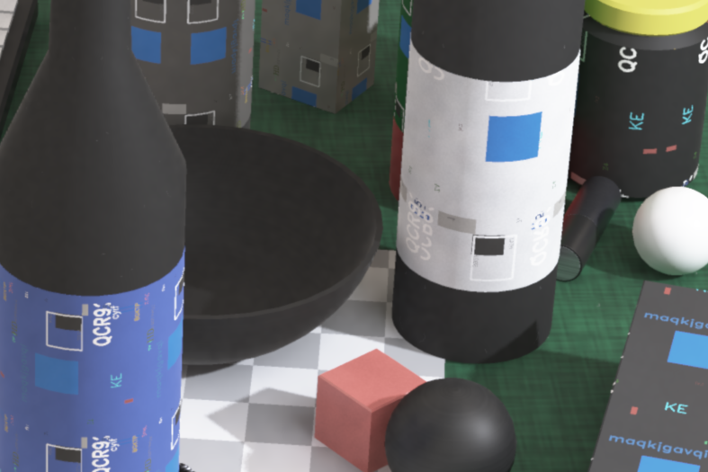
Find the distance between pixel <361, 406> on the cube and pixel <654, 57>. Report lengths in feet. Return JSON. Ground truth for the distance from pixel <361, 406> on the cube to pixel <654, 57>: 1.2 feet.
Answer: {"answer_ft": 1.2}
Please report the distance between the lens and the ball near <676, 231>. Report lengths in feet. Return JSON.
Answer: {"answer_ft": 6.5}
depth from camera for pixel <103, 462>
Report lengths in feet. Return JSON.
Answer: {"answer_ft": 5.5}
